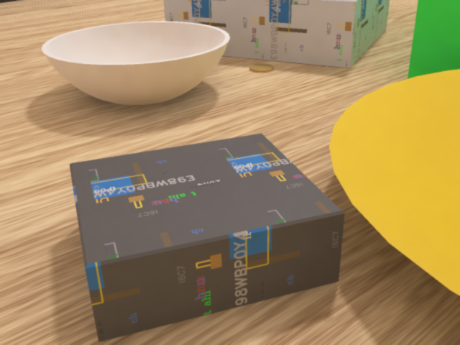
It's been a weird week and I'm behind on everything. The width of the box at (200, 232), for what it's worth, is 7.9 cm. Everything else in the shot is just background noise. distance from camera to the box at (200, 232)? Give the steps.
Actual size = 7.9 cm (as stated)
Opposite edges: (83, 252), (340, 209)
Size in the image = √((340 − 83)² + (252 − 209)²) = 261 px
Focal length ≈ 520 px
Depth = focal length × actual size / size in the image = 520 × 7.9 / 261 = 15.7 cm
